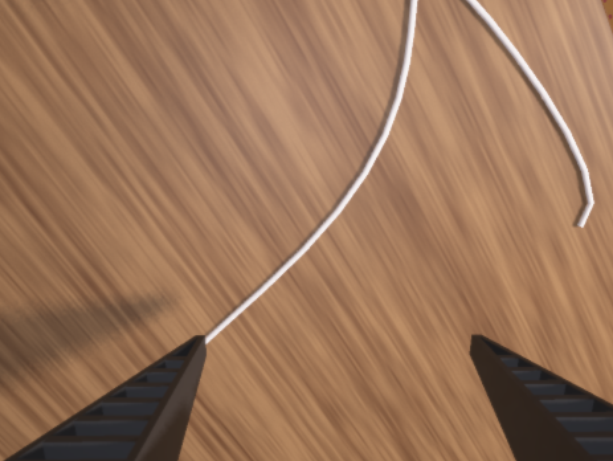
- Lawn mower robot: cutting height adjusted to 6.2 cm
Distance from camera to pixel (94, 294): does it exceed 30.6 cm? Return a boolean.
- false
